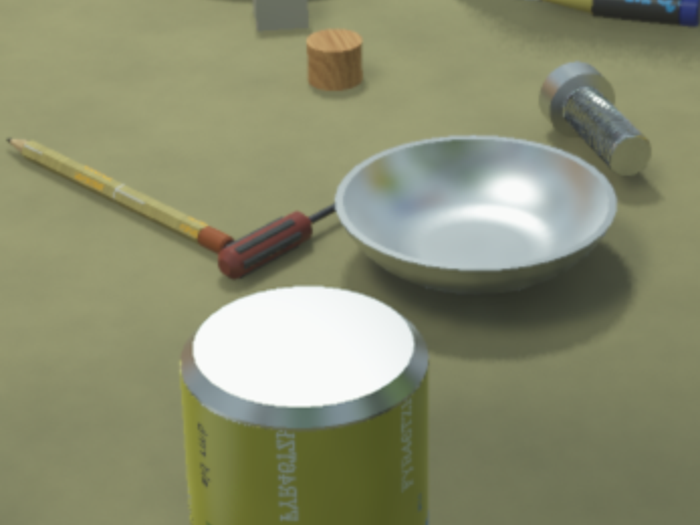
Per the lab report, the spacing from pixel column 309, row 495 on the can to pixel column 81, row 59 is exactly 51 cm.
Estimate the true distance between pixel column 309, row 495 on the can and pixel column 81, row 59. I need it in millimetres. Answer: 510
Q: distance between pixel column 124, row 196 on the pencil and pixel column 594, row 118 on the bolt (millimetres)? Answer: 203
